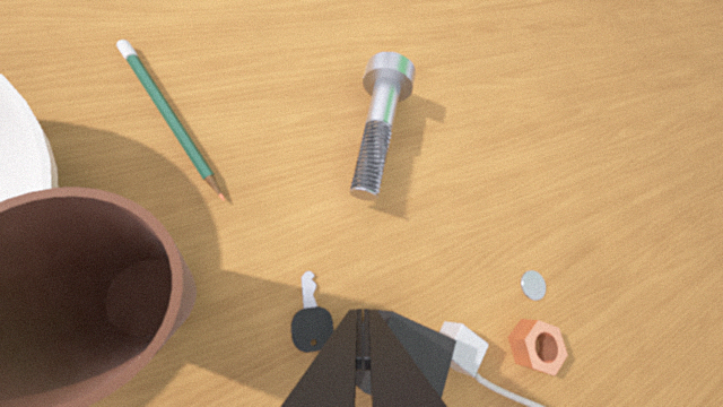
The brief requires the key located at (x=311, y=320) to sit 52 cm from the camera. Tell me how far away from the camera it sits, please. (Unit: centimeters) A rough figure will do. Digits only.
20
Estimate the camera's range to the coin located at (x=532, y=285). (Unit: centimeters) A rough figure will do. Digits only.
26
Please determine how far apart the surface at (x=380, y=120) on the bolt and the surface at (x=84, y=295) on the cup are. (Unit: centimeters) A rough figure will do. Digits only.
19
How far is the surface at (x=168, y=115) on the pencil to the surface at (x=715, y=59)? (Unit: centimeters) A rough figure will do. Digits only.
65
